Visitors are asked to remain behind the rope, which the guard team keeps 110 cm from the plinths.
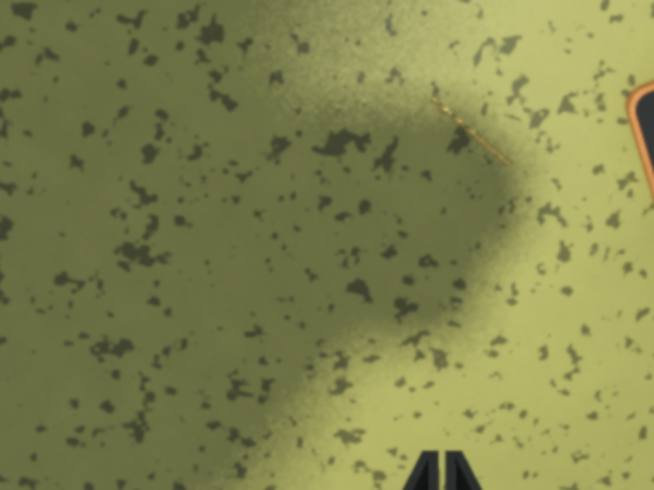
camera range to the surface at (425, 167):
45.2 cm
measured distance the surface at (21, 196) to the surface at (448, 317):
20.3 cm
